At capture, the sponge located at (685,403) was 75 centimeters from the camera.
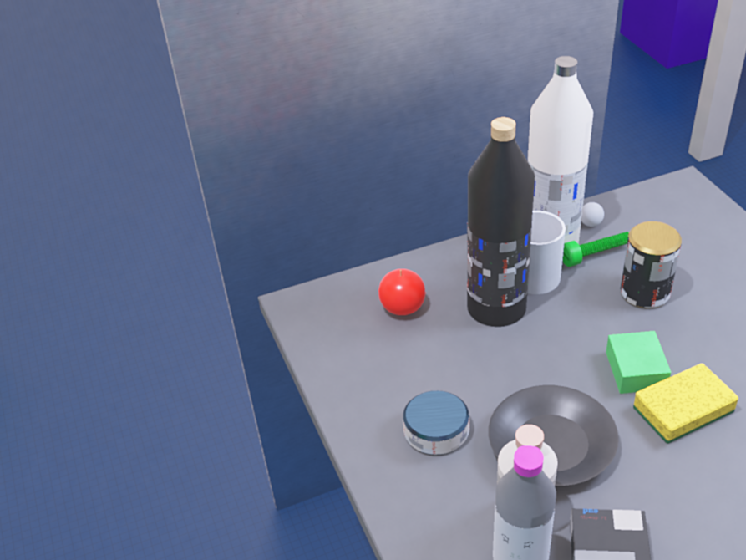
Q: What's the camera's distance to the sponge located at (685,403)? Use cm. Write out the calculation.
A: Distance from the camera ≈ 75.0 cm, as given
There's nothing to calculate: the depth is 75.0 cm.
